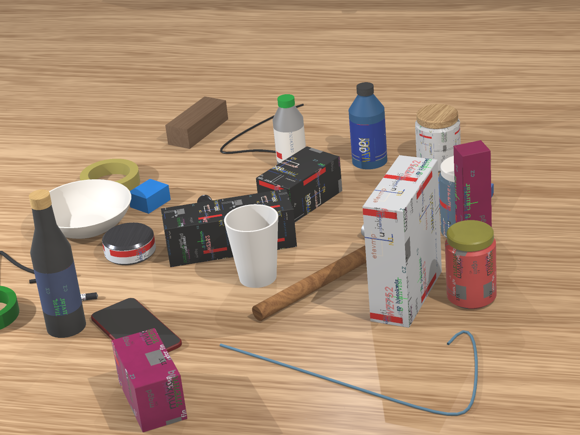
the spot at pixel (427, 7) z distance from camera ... 10 feet
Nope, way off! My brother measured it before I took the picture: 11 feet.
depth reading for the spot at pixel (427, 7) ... 11 feet
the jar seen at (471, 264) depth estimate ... 7.1 feet
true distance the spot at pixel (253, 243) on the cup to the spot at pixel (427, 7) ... 4.2 feet
